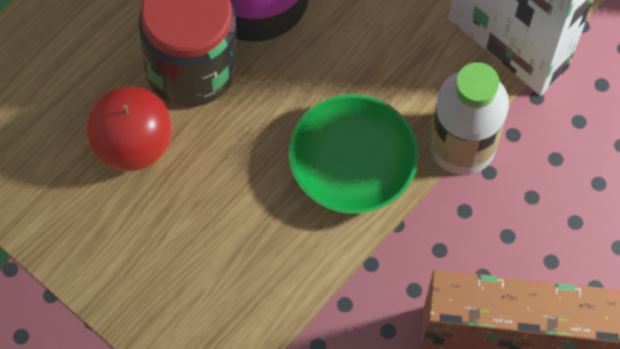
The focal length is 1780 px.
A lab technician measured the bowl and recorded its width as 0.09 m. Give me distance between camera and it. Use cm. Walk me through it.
Physical span ≈ 9.0 cm (your figure)
Edges: (289, 153), (417, 153)
Apparent span = 417 - 289 = 128 px
Distance from the camera = focal length * physical span / apparent span = 1780 * 9.0 / 128 = 125.2 cm
